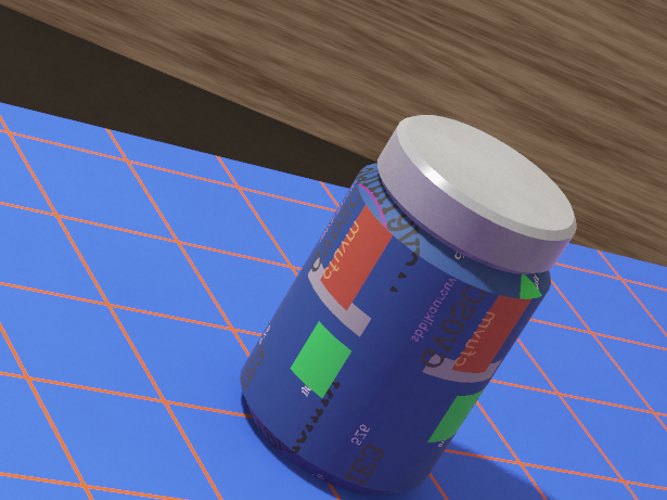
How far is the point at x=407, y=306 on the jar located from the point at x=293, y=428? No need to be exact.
5 centimetres

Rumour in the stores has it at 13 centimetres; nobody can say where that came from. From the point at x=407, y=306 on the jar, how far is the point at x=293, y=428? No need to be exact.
5 centimetres

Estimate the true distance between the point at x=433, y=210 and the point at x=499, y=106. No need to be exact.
290 centimetres

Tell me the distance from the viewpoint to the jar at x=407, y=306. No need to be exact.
71 centimetres

